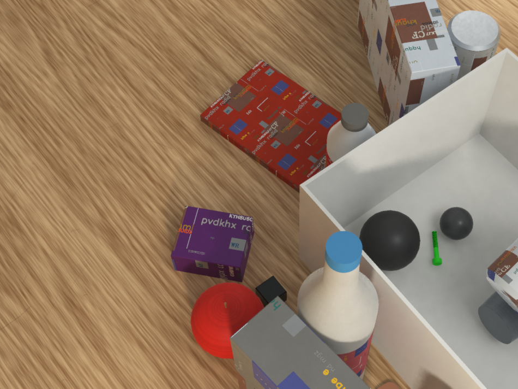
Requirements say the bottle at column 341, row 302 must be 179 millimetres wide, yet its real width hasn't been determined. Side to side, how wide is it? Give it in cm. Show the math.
Depth ≈ 76.9 cm
Edges: (298, 292), (377, 310)
Size in the image = √((377 - 298)² + (310 - 292)²) = 81 px
Focal length ≈ 830 px
Physical size = depth × size in the image / focal length = 76.9 × 81 / 830 = 7.5 cm
